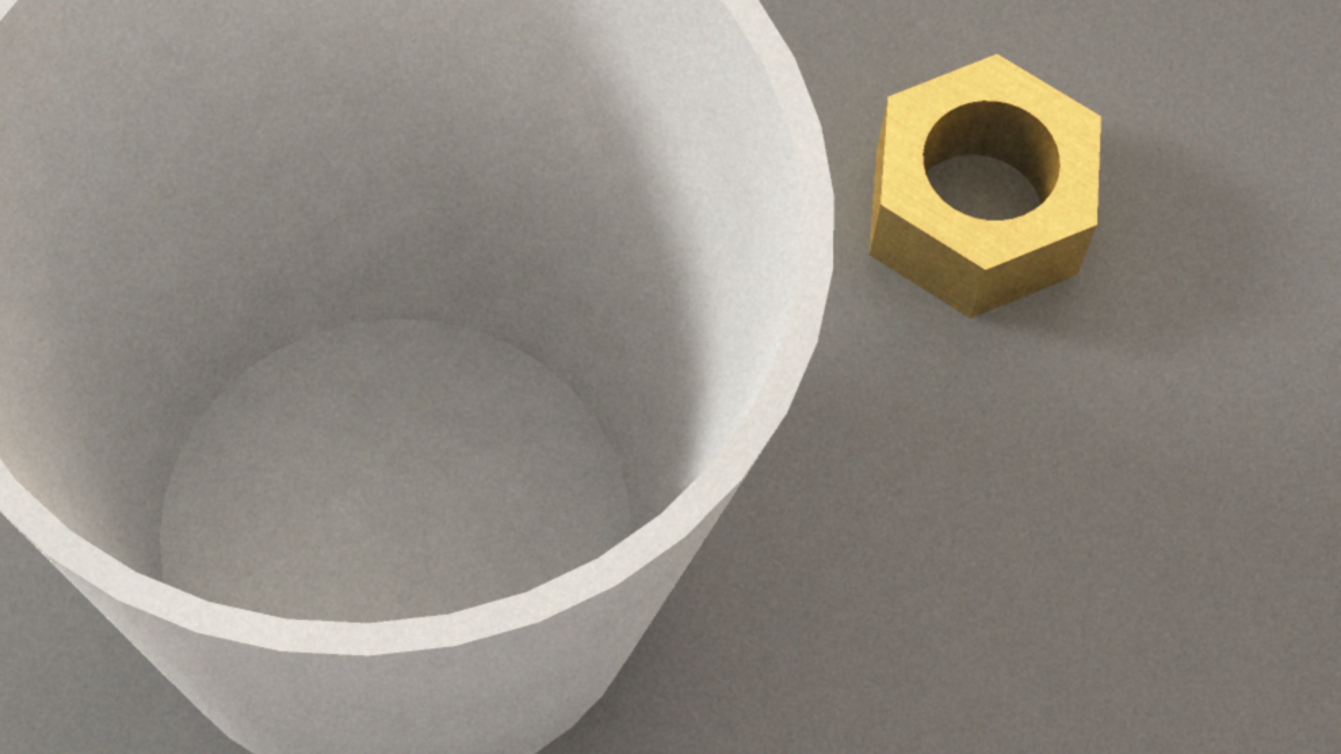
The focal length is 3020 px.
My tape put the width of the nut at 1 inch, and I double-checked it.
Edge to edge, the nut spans 1 inch.
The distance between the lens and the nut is 14.1 inches.
